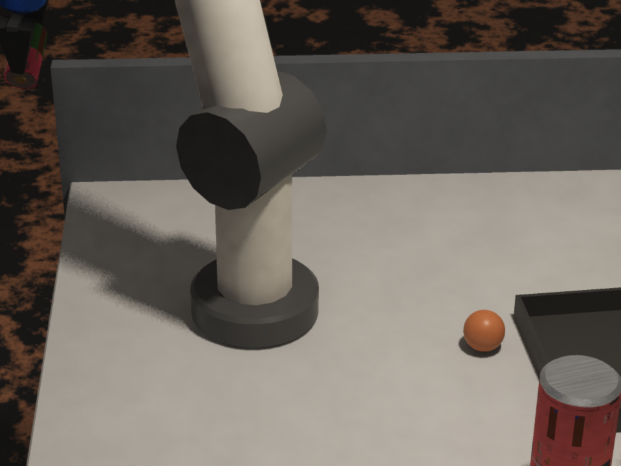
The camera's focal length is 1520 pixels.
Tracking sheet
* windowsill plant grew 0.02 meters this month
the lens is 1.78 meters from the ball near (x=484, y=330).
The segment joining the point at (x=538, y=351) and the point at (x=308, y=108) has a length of 0.39 meters.
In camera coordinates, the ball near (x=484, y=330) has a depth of 1.78 meters.
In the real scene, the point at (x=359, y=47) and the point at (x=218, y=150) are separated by 3.08 meters, point to point.
